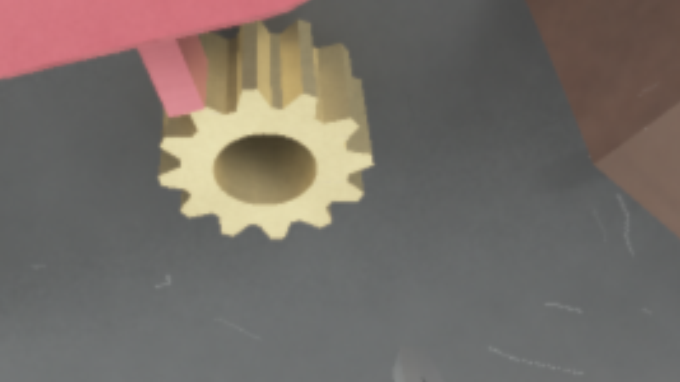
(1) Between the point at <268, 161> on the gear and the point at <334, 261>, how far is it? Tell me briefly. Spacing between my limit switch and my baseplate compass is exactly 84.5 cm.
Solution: Just about 3.8 cm.
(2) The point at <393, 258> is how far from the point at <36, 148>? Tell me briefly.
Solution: approx 7 cm
